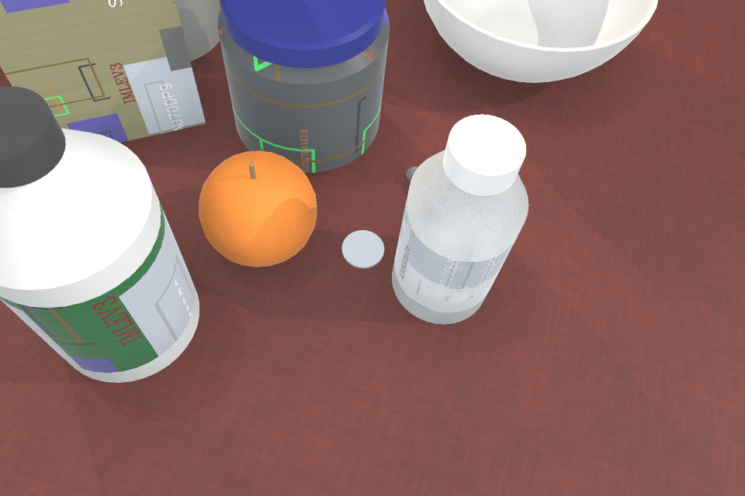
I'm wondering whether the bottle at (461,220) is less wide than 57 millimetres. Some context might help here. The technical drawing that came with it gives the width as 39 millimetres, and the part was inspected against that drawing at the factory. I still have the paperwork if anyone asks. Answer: yes
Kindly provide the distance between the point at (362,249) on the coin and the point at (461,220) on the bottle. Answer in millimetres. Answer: 79 millimetres
